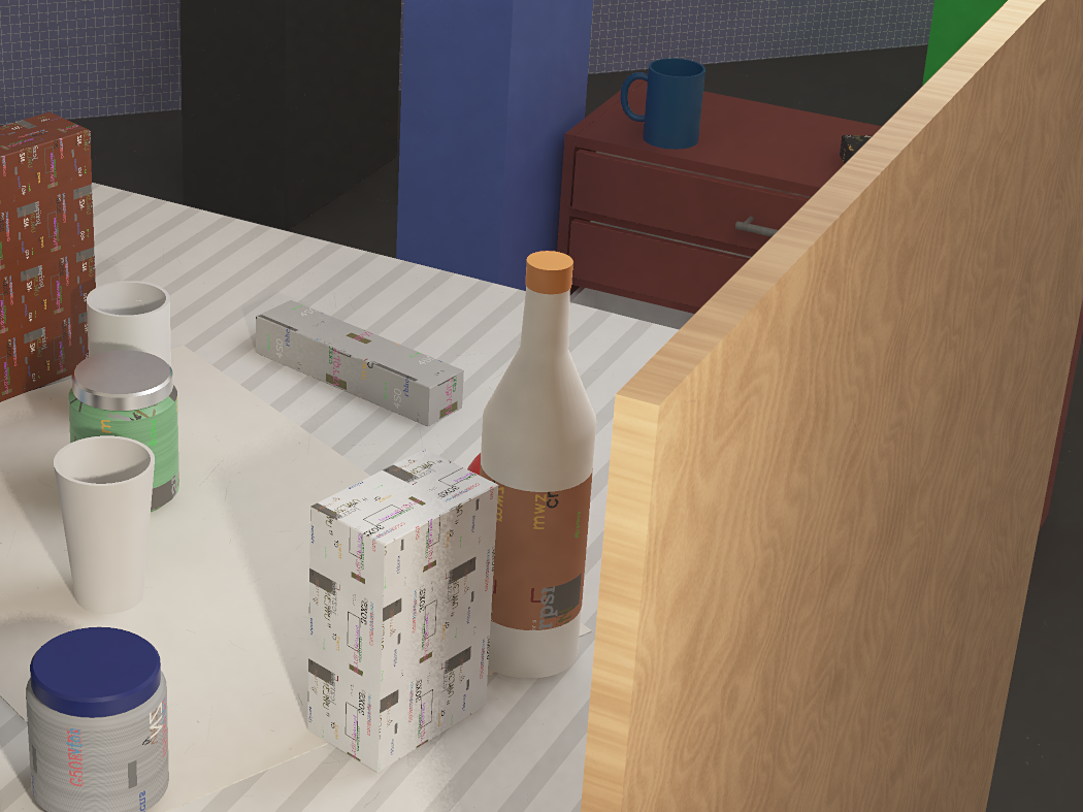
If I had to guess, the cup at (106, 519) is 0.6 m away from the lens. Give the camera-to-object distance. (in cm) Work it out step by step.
True span ≈ 6.0 cm
Edge pixels: (63, 524), (149, 524)
Span in pixels = 149 − 63 = 86 px
Focal length ≈ 2290 px
Distance from the camera = focal length × true span / span in pixels = 2290 × 6.0 / 86 = 159.8 cm
